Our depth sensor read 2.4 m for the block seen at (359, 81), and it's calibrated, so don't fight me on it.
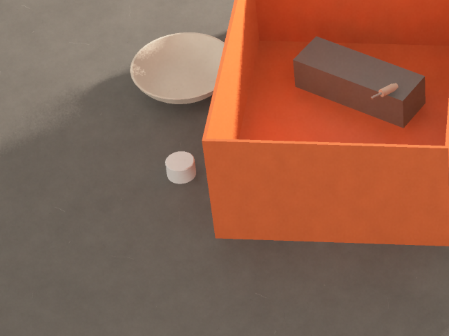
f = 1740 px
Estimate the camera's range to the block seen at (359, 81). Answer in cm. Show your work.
Depth = 240.0 cm (from the question)
So the depth is 240.0 cm.
